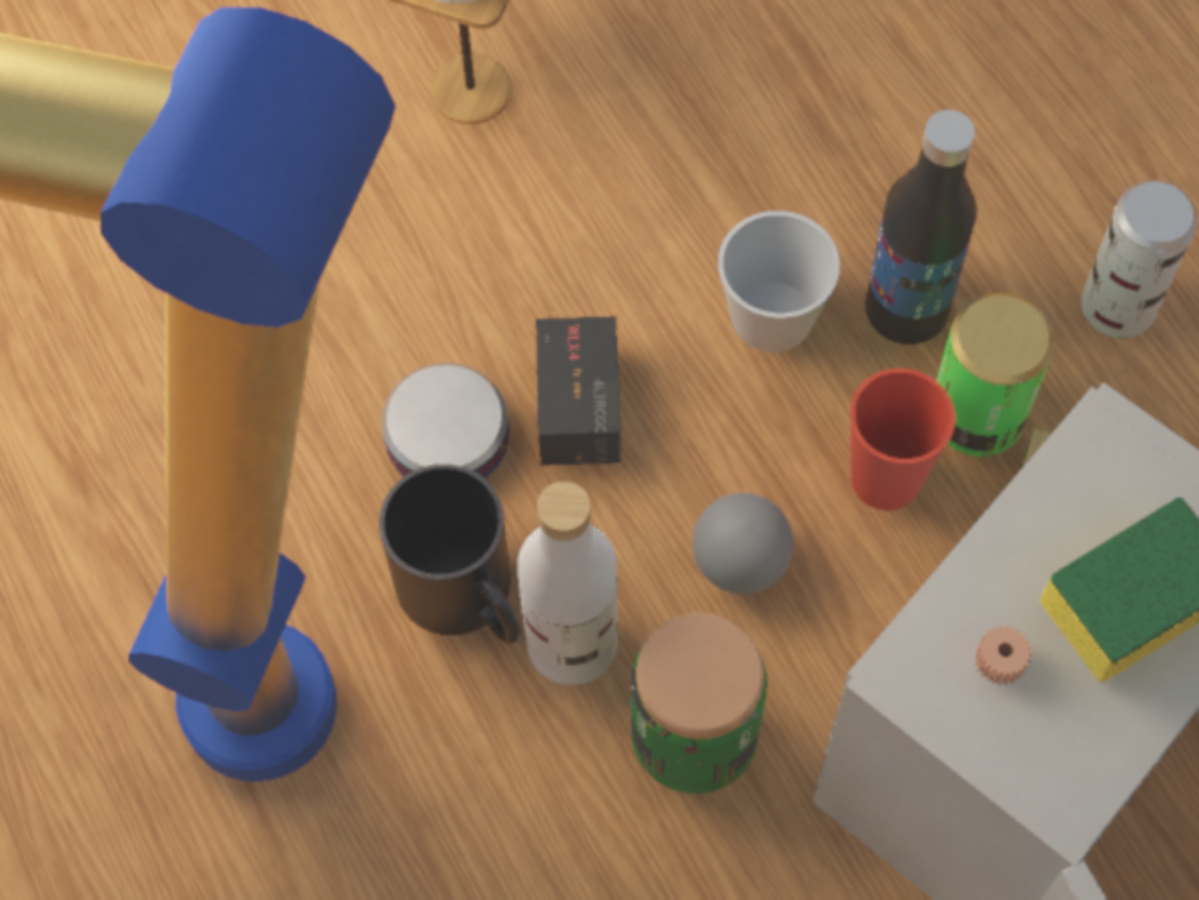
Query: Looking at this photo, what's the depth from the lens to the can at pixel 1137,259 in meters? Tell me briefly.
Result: It's 1.48 m away.
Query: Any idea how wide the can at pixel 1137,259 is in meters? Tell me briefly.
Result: About 0.05 m.
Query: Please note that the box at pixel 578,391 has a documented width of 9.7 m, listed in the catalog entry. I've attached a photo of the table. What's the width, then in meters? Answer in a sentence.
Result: About 0.05 m, going by the photo. Is 9.7 m a typo?
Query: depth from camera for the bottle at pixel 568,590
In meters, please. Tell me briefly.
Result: It's 1.33 m away.
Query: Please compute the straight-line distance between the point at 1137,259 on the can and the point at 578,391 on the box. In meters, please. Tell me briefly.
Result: The distance is about 0.38 m.
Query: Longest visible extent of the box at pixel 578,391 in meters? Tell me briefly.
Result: I make the box at pixel 578,391 about 0.1 m.
